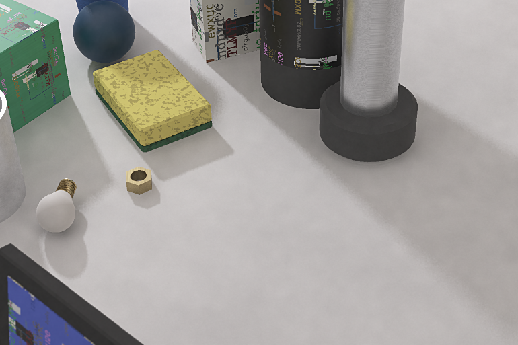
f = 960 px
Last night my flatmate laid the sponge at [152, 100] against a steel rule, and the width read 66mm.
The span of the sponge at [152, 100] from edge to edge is 66mm.
